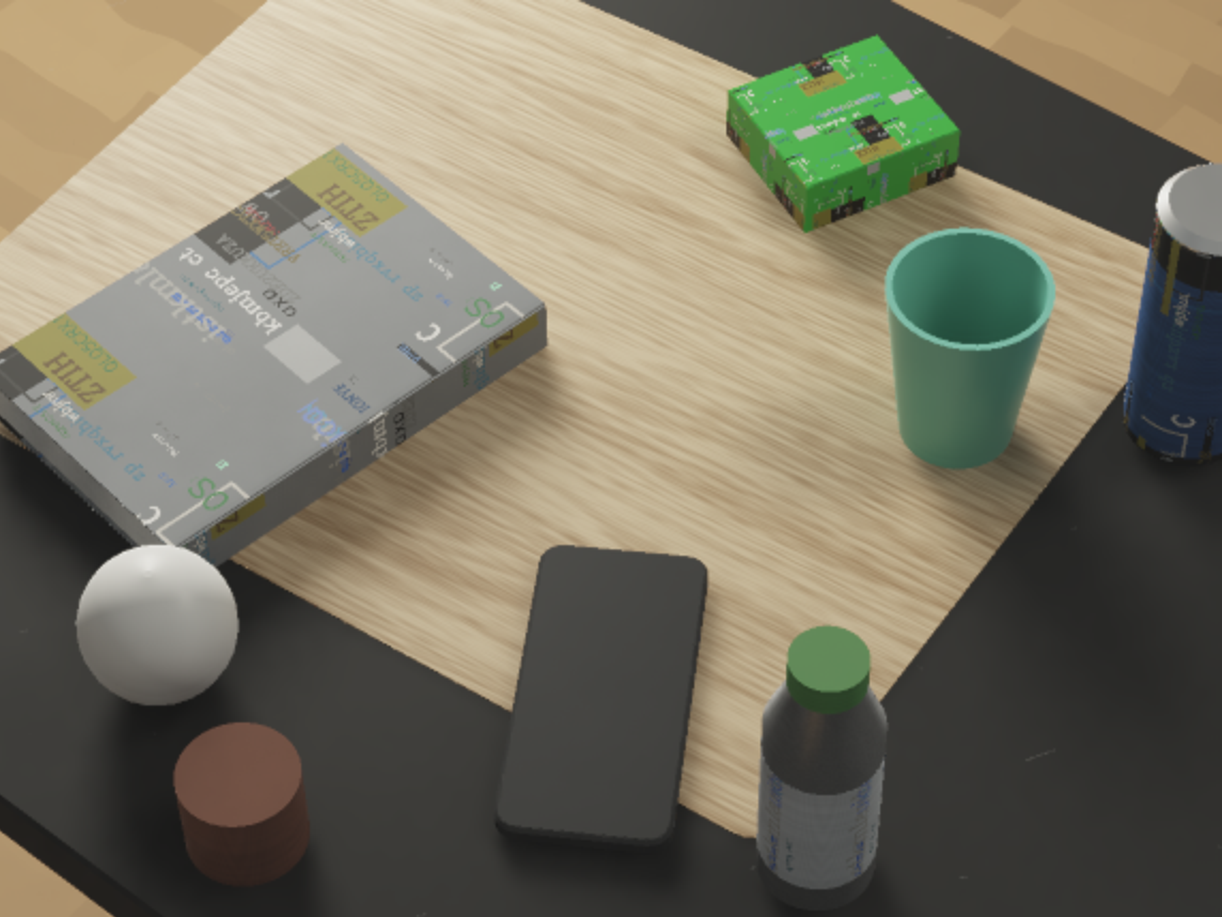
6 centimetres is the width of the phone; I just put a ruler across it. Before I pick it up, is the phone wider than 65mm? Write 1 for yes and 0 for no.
0

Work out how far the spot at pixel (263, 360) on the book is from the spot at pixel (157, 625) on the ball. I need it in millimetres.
150

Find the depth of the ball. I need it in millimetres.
1079

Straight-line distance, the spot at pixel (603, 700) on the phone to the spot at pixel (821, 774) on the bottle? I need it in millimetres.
127

